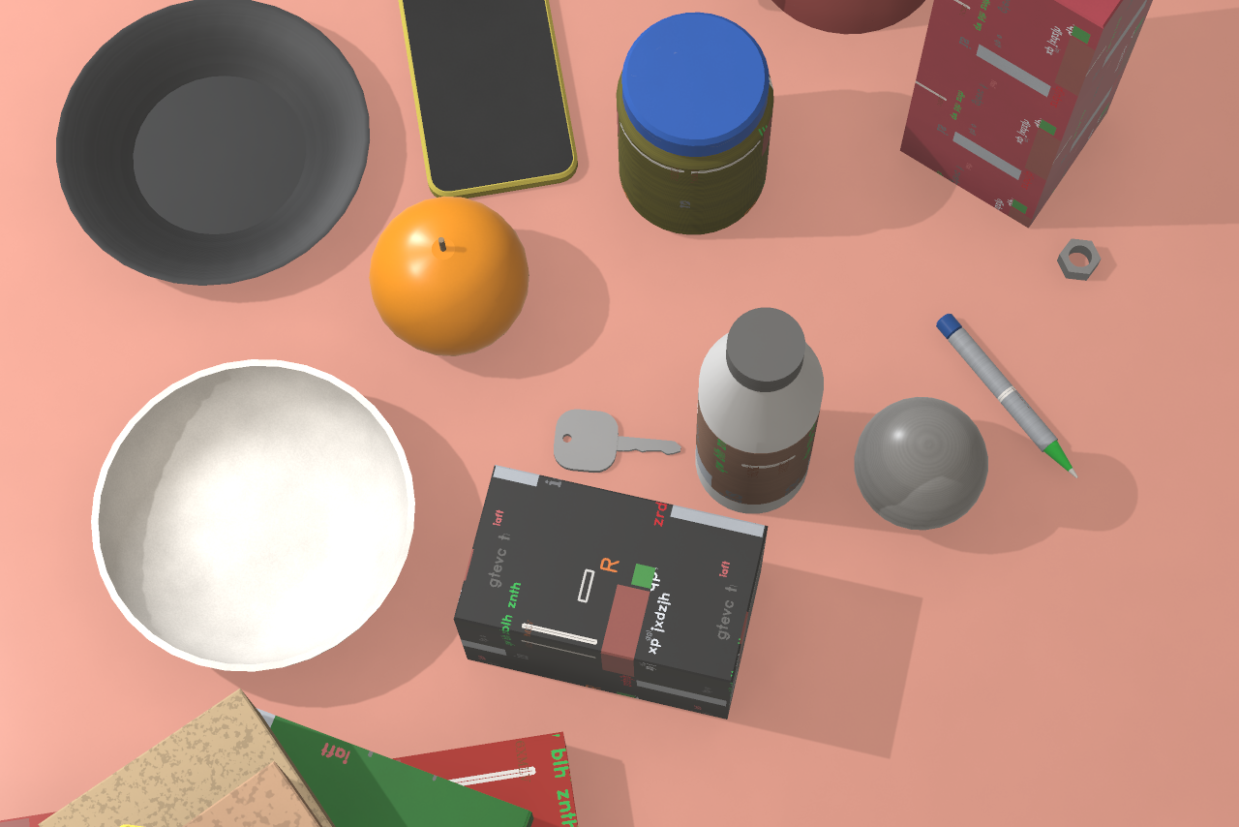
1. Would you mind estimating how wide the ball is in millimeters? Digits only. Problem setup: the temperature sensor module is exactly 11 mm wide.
55
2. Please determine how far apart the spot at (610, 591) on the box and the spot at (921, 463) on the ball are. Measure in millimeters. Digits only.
143
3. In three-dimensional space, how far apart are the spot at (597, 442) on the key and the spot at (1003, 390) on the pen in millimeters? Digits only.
179
